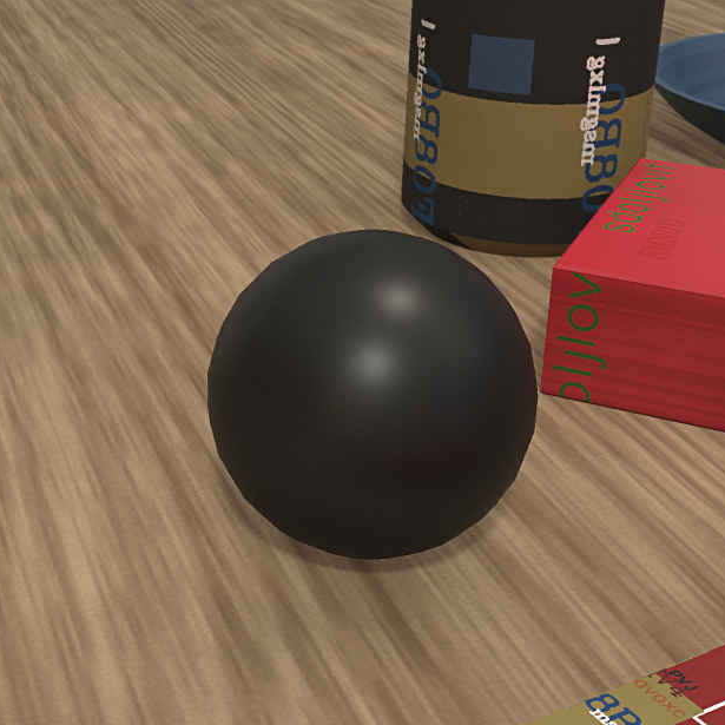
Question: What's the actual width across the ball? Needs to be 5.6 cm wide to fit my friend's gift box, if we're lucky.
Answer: 5.4 cm

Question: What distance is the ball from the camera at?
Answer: 22.5 cm

